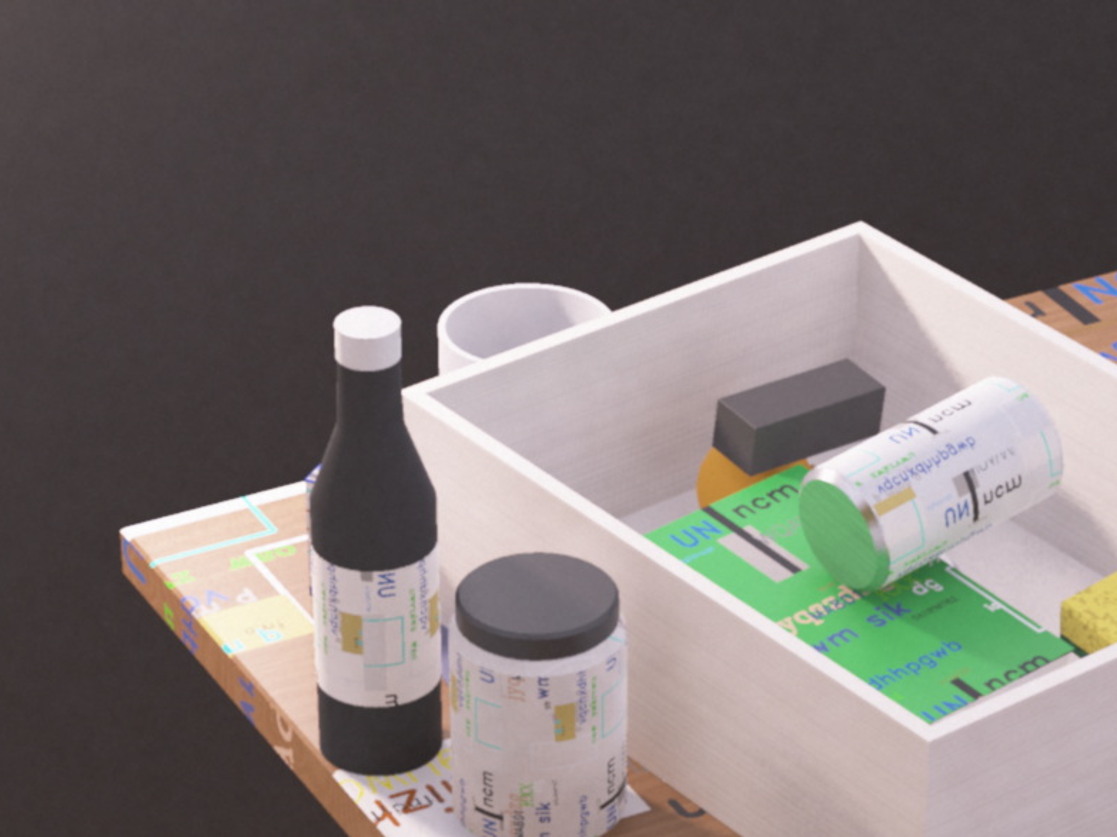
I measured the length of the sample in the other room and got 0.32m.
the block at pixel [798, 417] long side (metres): 0.09
